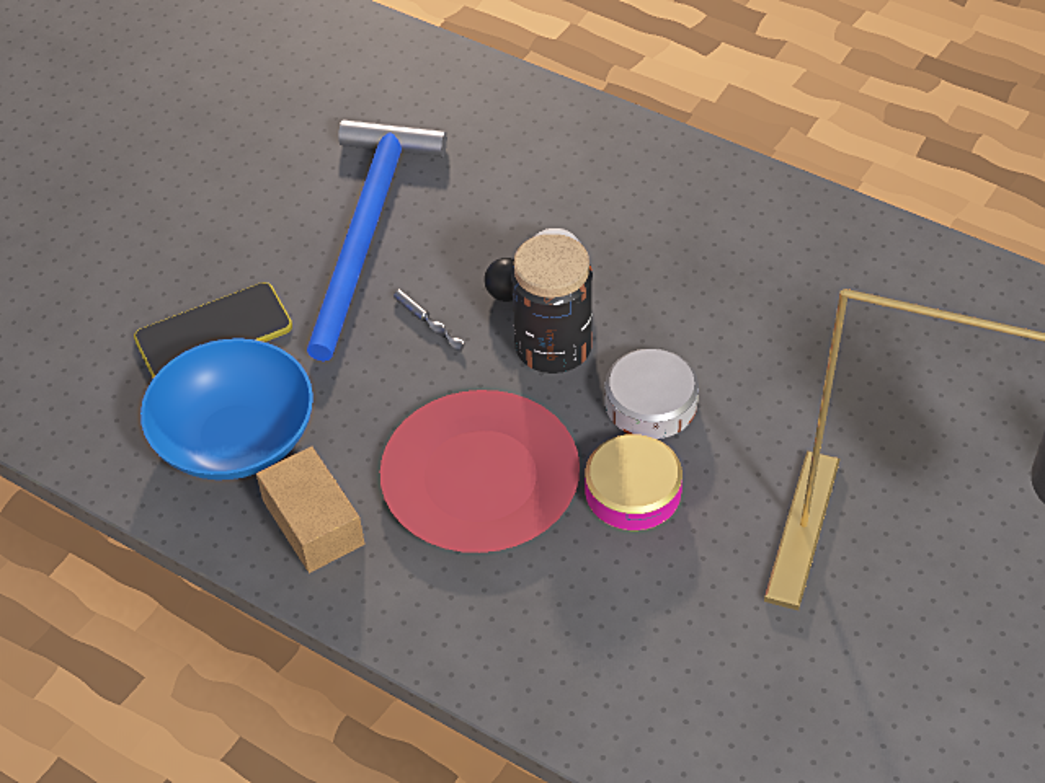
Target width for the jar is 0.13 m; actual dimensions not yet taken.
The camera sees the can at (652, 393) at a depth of 1.57 m.
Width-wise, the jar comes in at 0.07 m.
